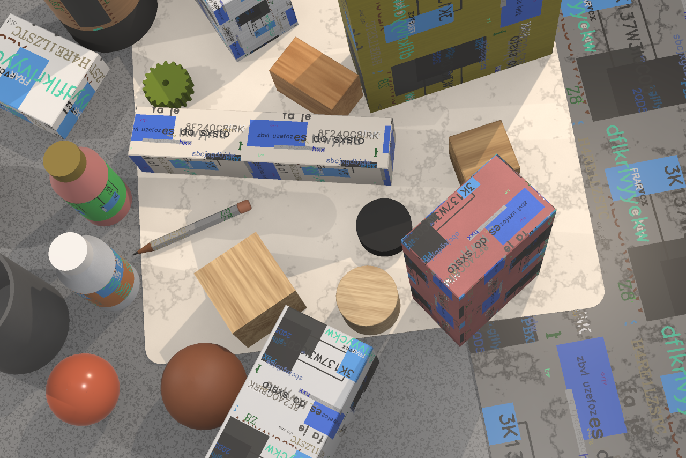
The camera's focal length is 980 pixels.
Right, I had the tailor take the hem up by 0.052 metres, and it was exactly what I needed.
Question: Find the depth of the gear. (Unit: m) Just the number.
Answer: 0.856

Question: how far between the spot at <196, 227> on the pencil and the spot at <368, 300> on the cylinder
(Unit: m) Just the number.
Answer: 0.166

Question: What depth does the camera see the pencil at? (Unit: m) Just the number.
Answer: 0.822

